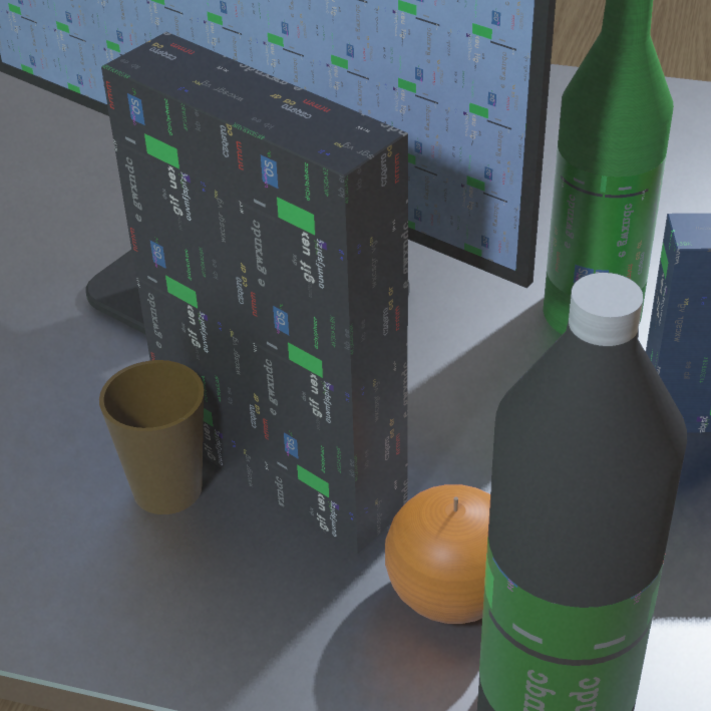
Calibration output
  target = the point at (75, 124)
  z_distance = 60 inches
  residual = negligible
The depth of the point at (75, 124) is 60 inches.
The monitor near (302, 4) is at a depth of 40 inches.
